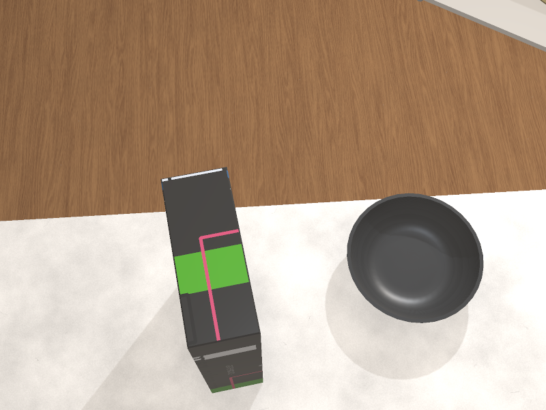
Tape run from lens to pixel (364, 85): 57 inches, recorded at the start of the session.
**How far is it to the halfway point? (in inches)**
28.5 inches

